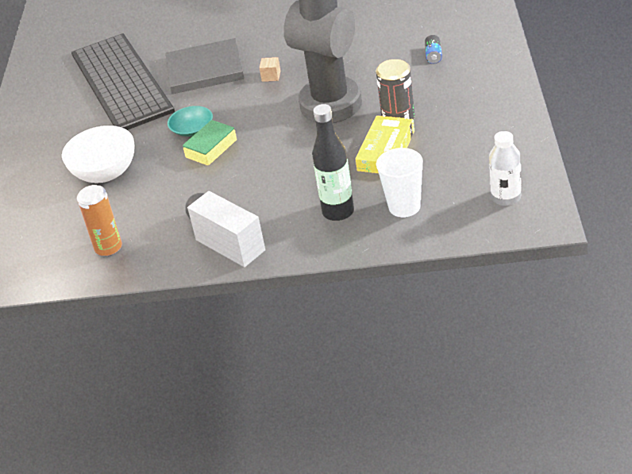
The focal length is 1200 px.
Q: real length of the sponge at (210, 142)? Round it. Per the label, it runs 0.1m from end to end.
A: 0.1m
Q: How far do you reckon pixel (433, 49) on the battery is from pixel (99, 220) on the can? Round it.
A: 0.8m
